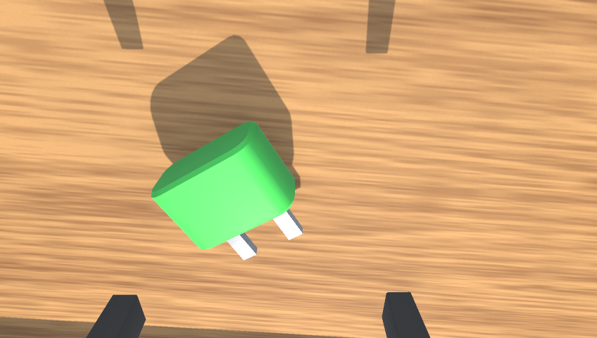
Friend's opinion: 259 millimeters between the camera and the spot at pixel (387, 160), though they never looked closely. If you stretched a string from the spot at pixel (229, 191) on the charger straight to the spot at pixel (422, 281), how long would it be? 110 millimeters
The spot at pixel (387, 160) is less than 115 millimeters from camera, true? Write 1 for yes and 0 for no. 0
